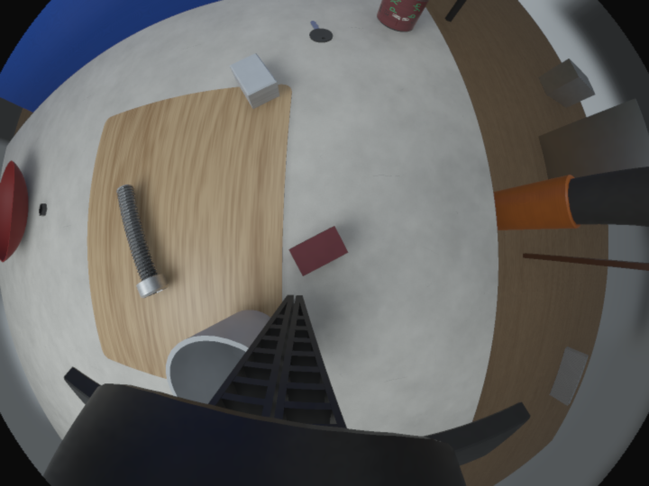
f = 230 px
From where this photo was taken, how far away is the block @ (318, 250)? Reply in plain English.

The camera is 16.6 centimeters from the block @ (318, 250).

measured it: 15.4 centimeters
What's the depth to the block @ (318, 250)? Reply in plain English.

I'll go with the given 15.4 centimeters.

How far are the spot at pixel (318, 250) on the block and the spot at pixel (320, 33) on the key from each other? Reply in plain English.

I get 23.3 centimeters.

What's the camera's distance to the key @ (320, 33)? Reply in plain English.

The depth is 17.3 centimeters.

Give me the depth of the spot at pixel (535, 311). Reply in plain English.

115.8 centimeters from the camera.

